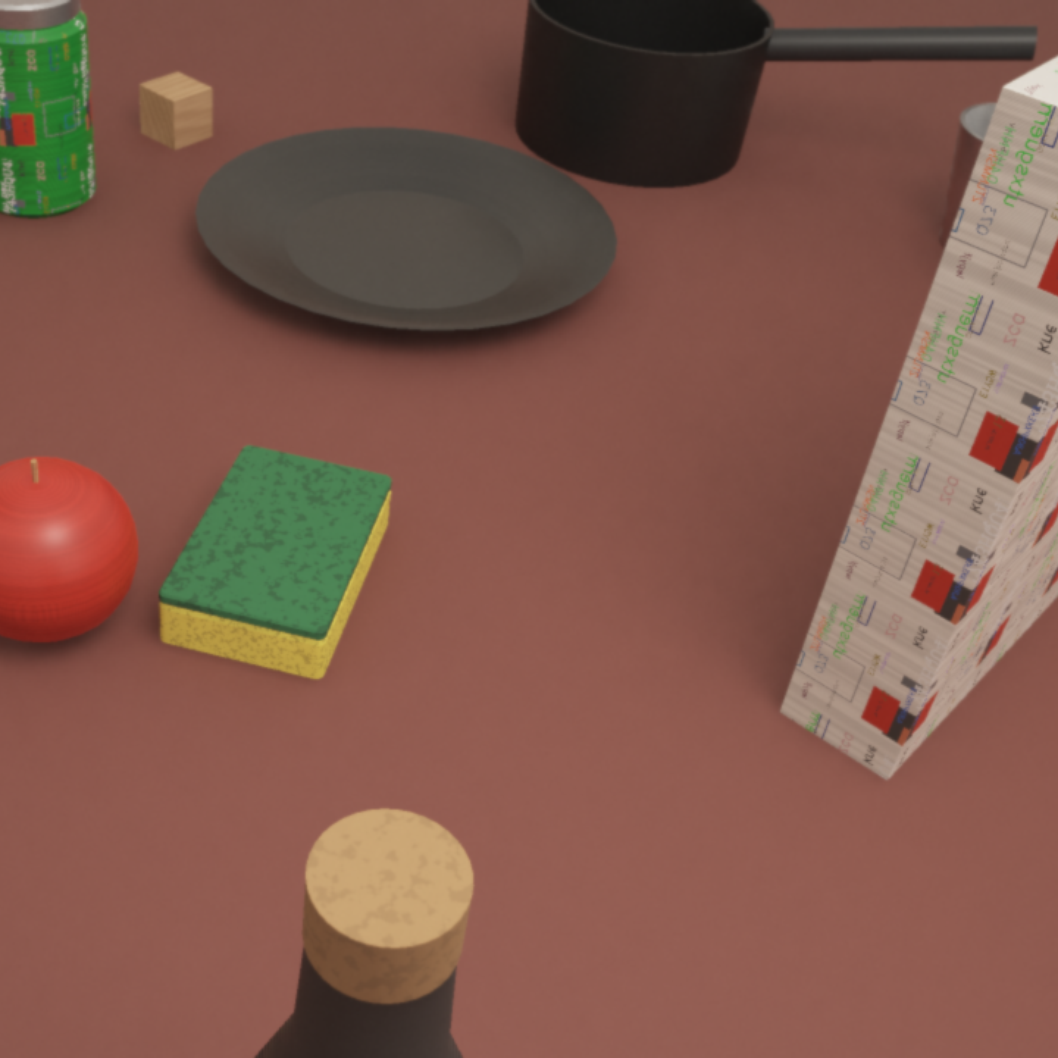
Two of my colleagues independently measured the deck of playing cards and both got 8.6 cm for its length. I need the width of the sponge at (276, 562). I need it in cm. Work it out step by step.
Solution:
Depth: about 63.8 cm
Opposite edges: (190, 538), (364, 580)
Span in pixels = sqrt((364 - 190)^2 + (580 - 538)^2) = 179 px
Focal length: about 1450 px
True span = depth * span in pixels / focal length = 63.8 * 179 / 1450 = 7.9 cm
